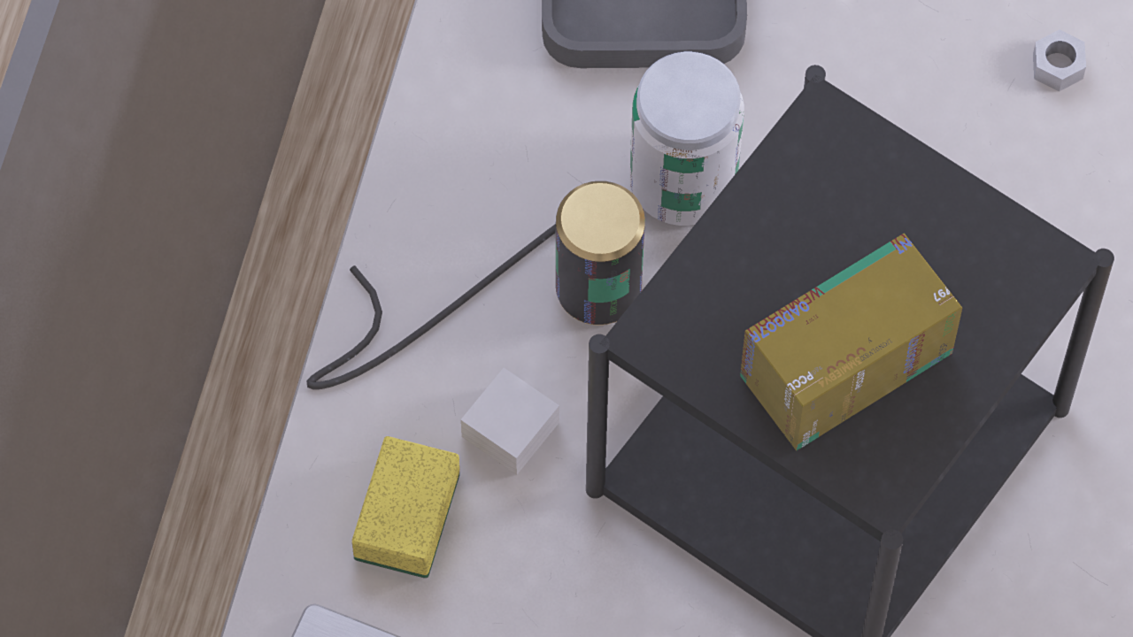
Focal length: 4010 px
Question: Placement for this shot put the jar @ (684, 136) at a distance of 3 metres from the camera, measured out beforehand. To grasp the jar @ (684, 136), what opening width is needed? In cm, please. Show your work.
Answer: Distance from the camera ≈ 300.0 cm (from the question)
Edges: (631, 136), (741, 141)
Apparent size = √((741 - 631)² + (141 - 136)²) = 110 px
Actual size = distance from the camera · apparent size / focal length = 300.0 · 110 / 4010 = 8.2 cm
